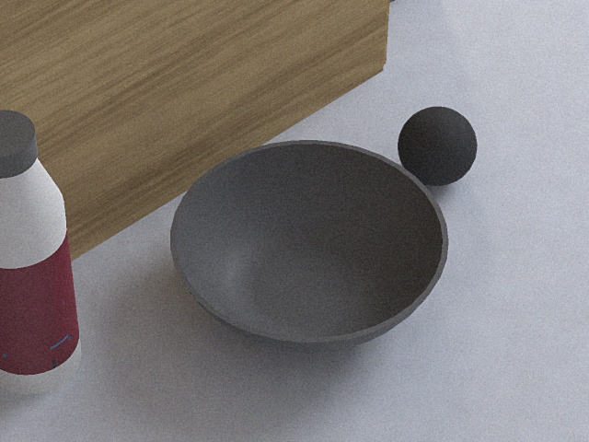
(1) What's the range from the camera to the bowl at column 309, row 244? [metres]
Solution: 0.957
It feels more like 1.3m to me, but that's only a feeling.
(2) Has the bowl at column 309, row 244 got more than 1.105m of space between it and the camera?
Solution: Nope.
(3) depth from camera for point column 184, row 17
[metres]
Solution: 0.906
